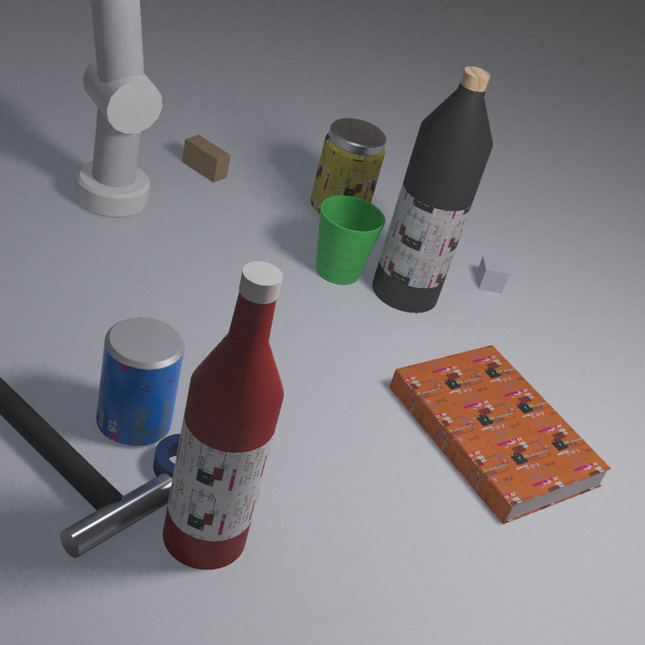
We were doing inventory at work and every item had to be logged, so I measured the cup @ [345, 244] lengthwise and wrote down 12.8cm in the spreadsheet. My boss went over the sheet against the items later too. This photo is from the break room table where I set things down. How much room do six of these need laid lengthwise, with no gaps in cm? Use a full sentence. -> That would be 76.8cm.
